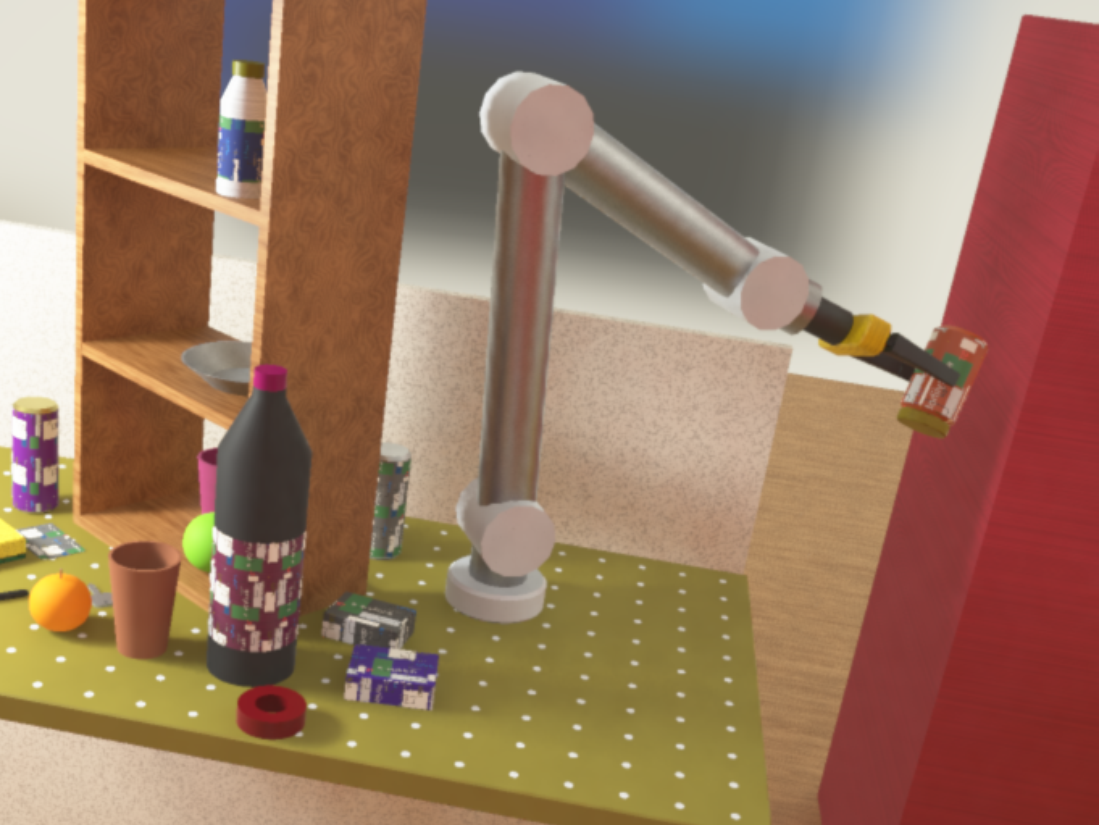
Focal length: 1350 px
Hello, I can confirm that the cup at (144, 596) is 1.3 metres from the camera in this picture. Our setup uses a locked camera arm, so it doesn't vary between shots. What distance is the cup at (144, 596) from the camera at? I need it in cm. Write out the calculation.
Distance = 130.0 cm (your figure)
No estimate is needed, so the answer is 130.0 cm.
